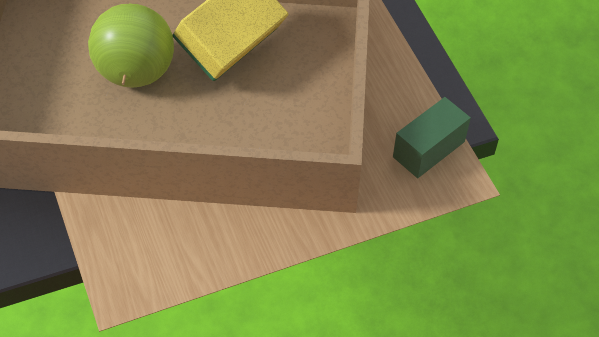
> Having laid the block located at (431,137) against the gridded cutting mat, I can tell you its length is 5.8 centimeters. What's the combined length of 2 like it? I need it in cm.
11.6 centimetres
